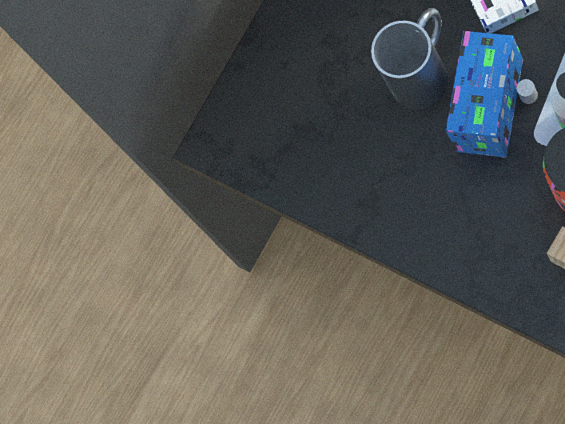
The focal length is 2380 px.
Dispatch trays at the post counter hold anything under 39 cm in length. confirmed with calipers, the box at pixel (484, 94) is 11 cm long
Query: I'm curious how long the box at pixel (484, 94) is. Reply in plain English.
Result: 11 cm.
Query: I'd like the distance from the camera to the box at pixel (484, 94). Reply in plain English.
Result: That's 214 cm.
